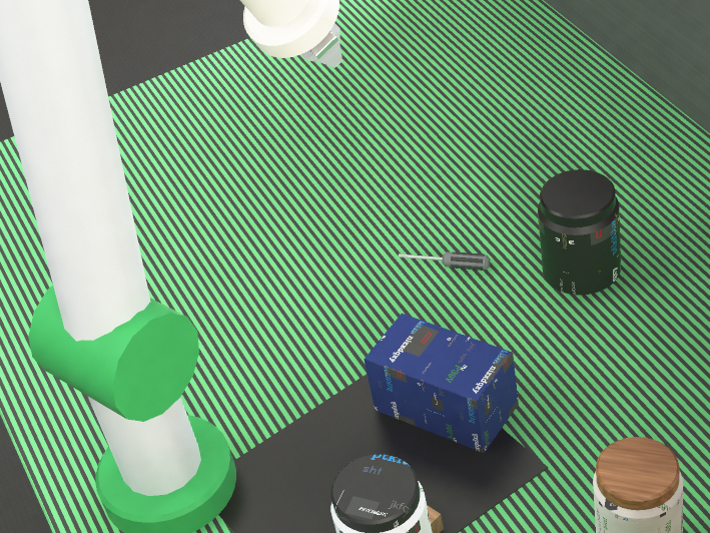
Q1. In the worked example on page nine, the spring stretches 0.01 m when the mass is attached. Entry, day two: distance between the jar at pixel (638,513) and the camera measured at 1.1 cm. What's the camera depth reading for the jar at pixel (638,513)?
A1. 1.1 cm can't be right. It looks like about 1.089 m.

